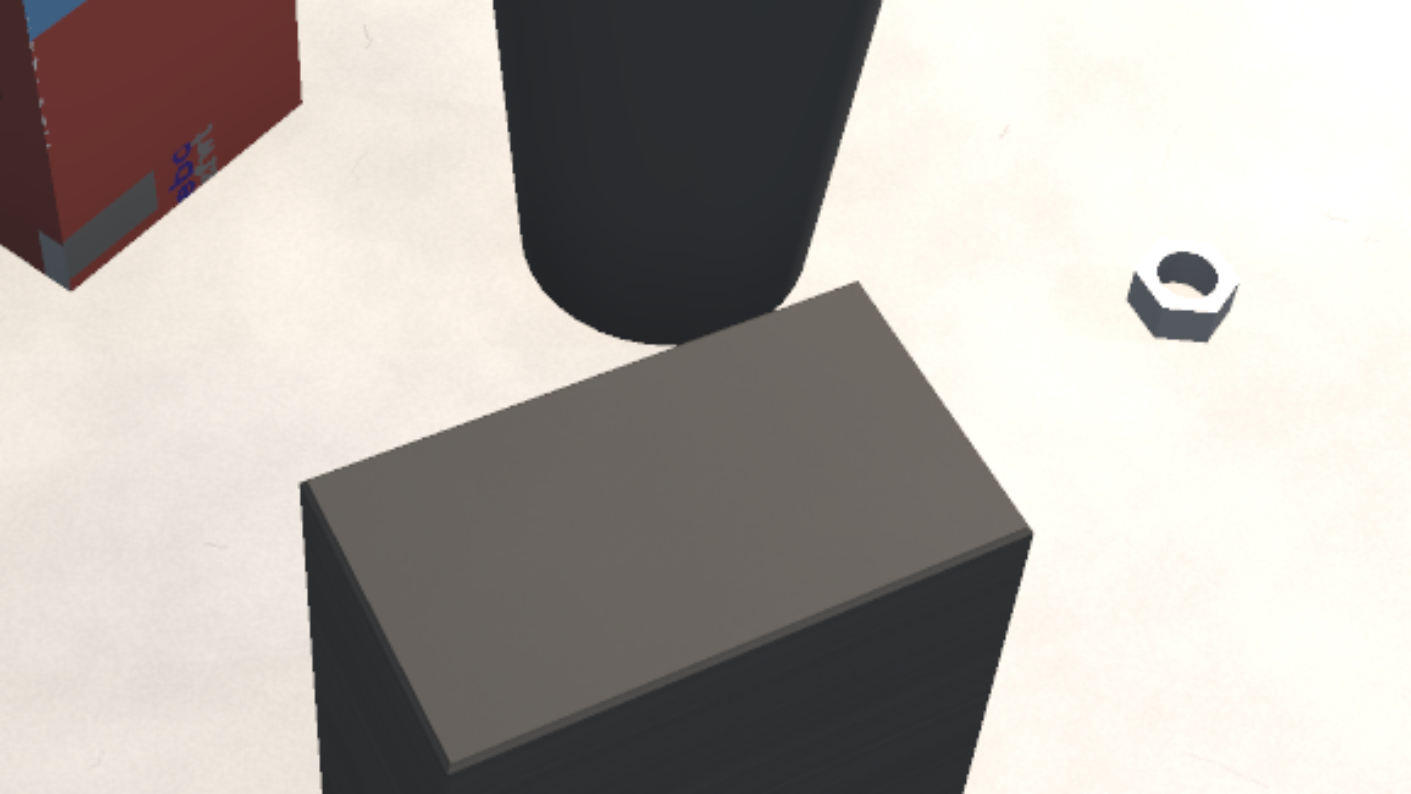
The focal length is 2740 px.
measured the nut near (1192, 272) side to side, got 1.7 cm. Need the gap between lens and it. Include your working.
Physical span ≈ 1.7 cm (given)
Opposite edges: (1134, 273), (1229, 305)
Span in pixels = √((1229 - 1134)² + (305 - 273)²) = 100 px
Distance = focal length × physical span / span in pixels = 2740 × 1.7 / 100 = 46.6 cm
